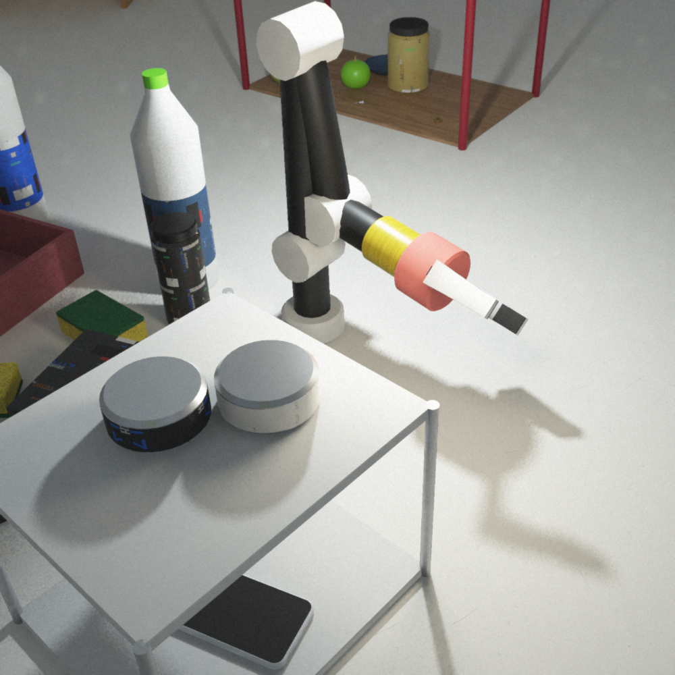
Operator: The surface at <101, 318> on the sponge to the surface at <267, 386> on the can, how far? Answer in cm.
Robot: approx 52.8 cm
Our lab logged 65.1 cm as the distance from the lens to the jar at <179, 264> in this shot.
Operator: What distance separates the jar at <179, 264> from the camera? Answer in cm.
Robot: Depth: 65.1 cm.
